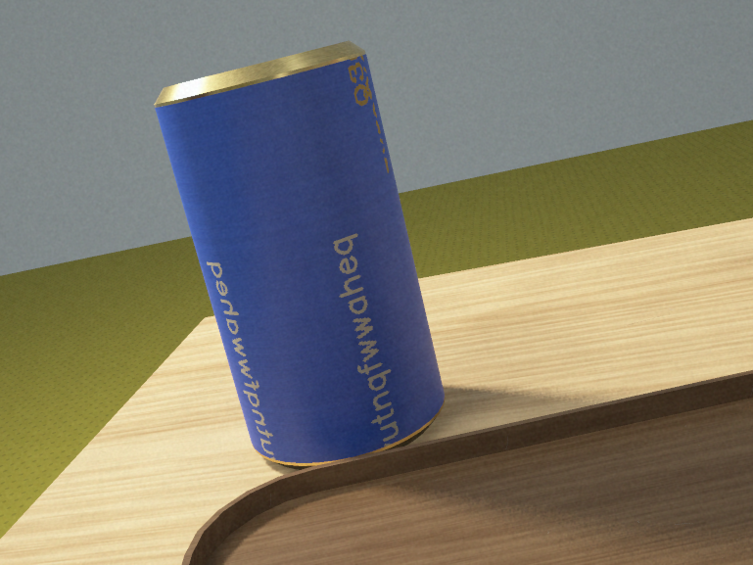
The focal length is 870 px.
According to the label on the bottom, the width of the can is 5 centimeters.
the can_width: 5 centimeters.
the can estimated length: 9 centimeters.
